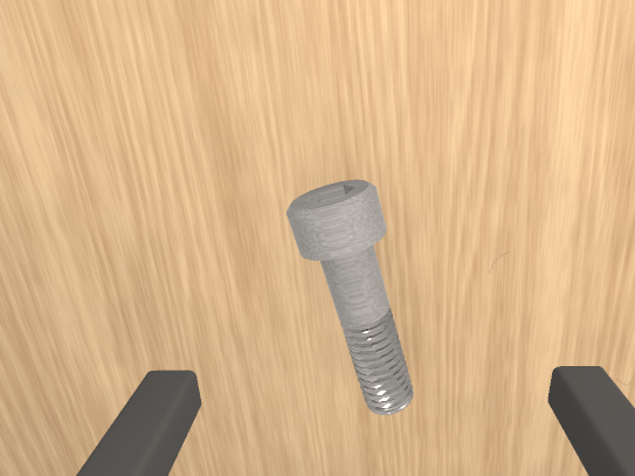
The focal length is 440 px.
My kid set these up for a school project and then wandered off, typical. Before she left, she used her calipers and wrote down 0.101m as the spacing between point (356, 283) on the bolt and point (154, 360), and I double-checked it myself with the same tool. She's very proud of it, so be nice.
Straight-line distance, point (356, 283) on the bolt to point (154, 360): 0.101m.
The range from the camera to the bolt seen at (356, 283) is 0.146m.
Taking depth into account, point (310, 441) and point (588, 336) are 0.132m apart.
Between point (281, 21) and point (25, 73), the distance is 0.087m.
